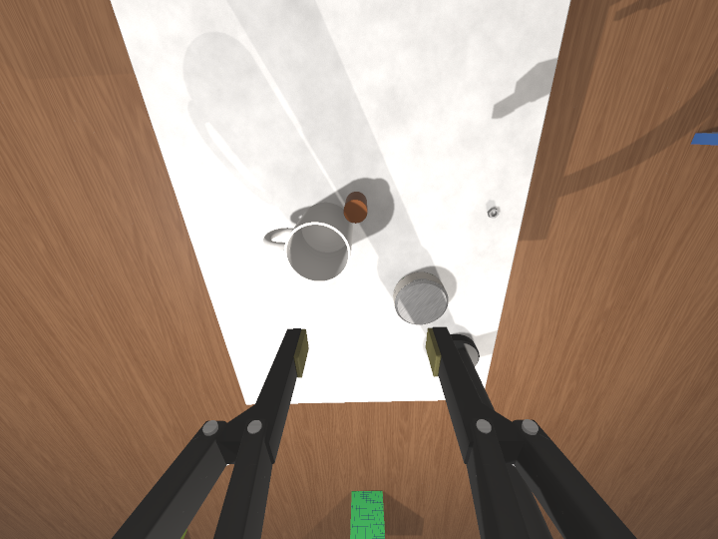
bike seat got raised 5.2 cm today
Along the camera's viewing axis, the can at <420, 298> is 43.7 cm out.
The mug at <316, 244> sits 43.1 cm from the camera.
